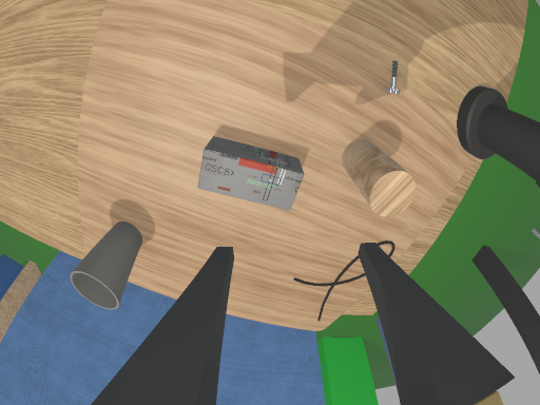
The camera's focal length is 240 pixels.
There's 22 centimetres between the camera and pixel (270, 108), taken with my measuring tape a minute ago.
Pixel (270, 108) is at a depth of 22 centimetres.
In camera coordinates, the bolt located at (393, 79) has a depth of 19 centimetres.
